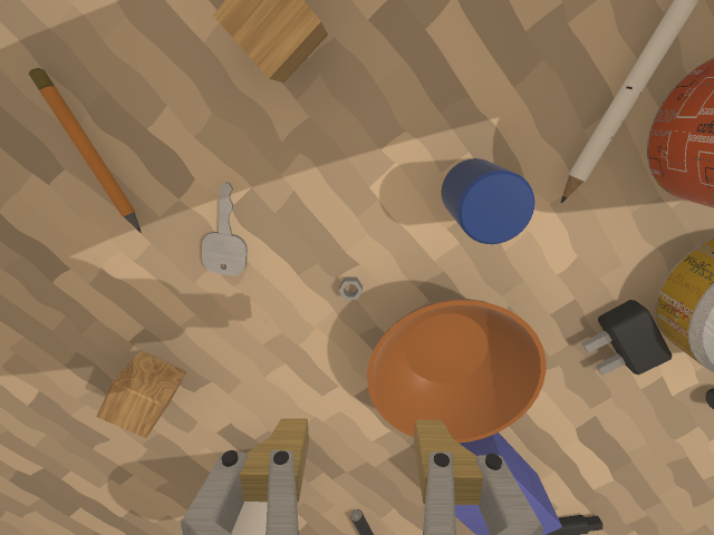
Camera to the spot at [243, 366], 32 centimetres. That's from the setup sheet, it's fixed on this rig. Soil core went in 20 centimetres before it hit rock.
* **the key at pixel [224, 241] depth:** 27.3 centimetres
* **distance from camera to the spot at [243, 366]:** 32 centimetres
